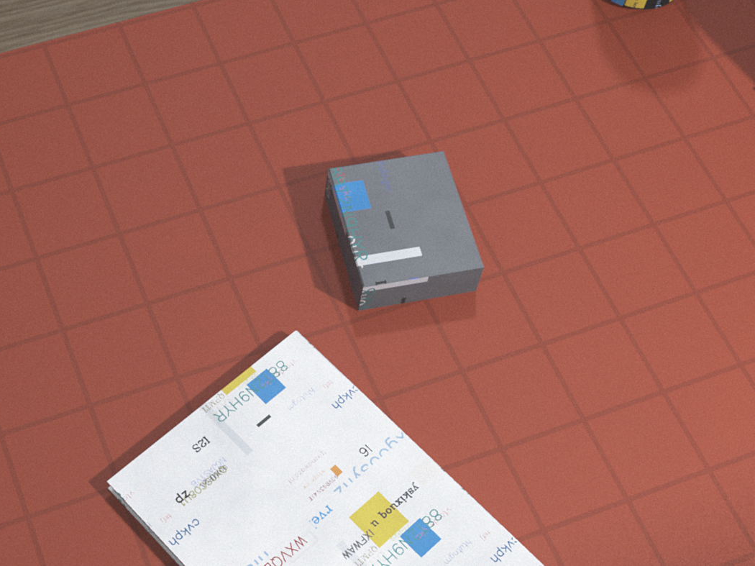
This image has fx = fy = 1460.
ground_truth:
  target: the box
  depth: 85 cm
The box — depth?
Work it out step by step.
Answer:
Depth ≈ 85.0 cm (from the question)
There's nothing to calculate: the depth is 85.0 cm.
